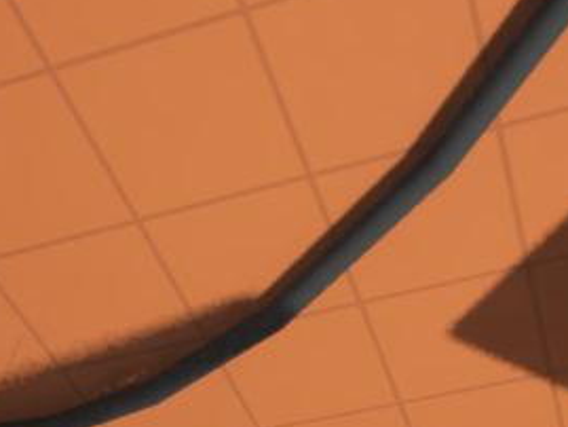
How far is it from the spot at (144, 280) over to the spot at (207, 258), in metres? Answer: 0.014
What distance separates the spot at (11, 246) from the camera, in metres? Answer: 0.174
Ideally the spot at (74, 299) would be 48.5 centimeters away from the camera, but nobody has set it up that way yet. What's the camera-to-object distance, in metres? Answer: 0.183
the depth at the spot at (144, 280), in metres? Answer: 0.18
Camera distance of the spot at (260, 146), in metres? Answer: 0.159
